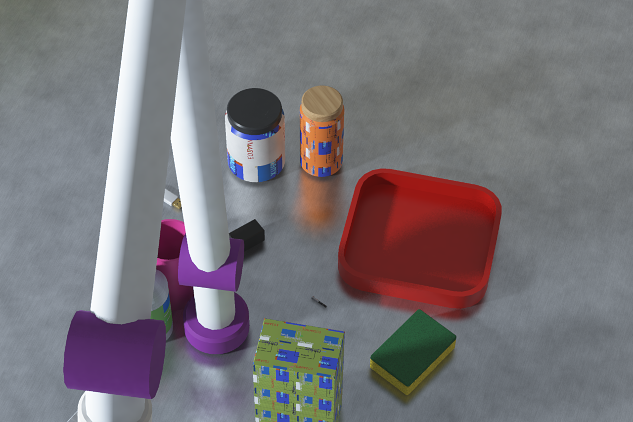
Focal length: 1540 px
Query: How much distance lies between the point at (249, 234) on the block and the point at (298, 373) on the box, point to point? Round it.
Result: 1ft
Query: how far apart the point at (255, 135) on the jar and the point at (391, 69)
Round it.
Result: 1ft
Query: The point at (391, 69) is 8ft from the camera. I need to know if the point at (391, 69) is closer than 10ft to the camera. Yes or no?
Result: yes
